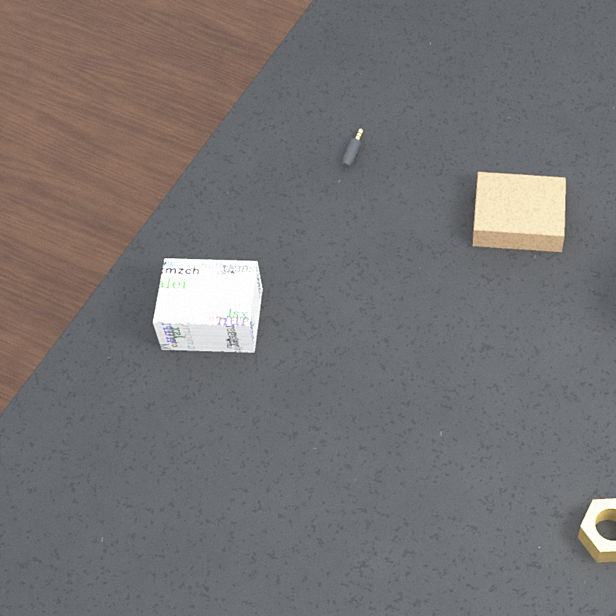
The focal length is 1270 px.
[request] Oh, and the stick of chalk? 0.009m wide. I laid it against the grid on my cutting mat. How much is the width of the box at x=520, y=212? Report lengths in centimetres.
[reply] That'd be about 7.2 centimeters.
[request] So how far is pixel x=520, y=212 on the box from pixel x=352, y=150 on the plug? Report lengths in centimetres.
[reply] They're about 15.9 centimeters apart.
